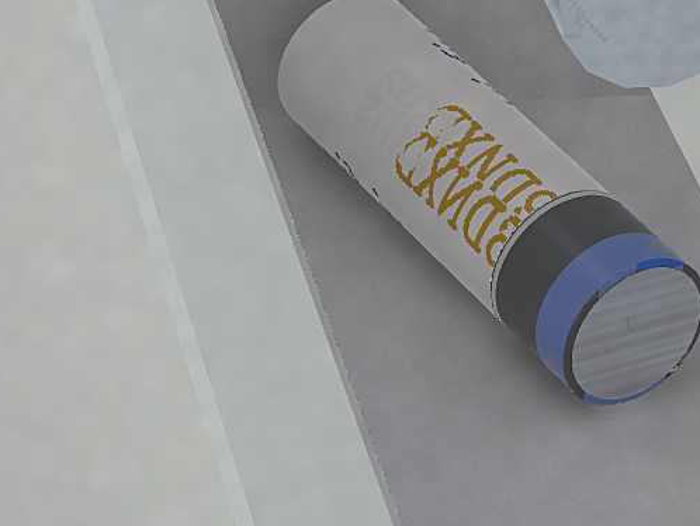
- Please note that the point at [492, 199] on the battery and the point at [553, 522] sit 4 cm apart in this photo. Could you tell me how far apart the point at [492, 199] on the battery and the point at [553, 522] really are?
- 4 cm
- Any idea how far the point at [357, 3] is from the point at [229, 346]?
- 20.6 cm
